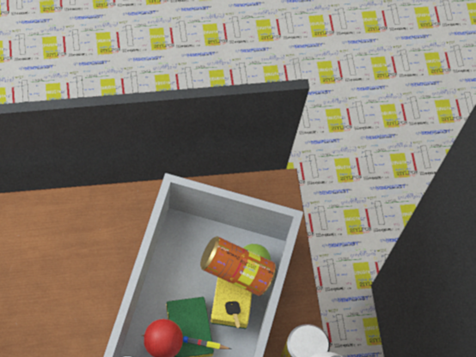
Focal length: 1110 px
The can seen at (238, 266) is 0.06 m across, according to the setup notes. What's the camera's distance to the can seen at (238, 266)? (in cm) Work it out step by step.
Physical size = 6.0 cm (given)
Endpoints: (230, 283), (245, 250)
Size in pixels = √((245 − 230)² + (283 − 250)²) = 36 px
Depth = focal length × physical size ÷ size in pixels = 1110 × 6.0 ÷ 36 = 185.0 cm
